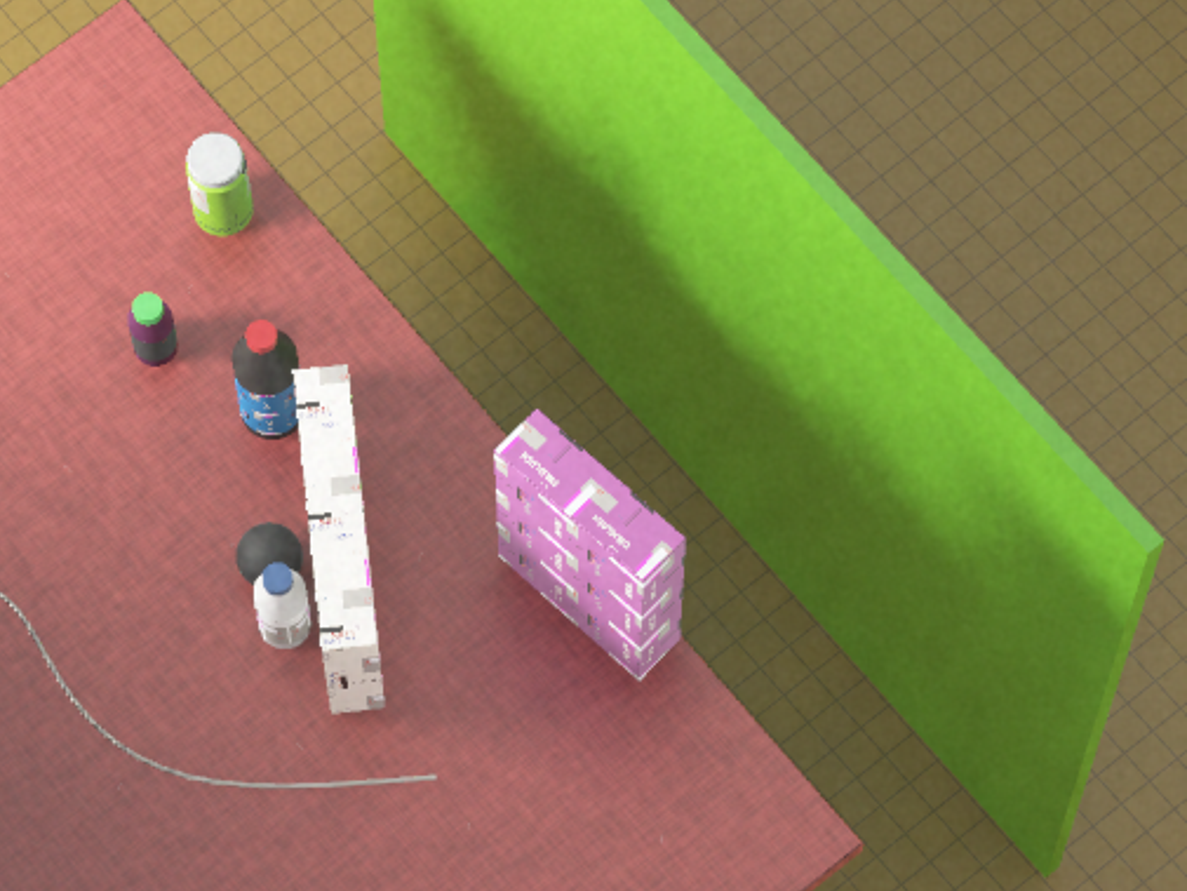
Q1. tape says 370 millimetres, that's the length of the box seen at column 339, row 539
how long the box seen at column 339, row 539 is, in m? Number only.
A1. 0.37

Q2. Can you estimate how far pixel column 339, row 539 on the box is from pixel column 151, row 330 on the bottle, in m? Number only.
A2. 0.38

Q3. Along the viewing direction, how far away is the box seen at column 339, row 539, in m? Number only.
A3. 5.13

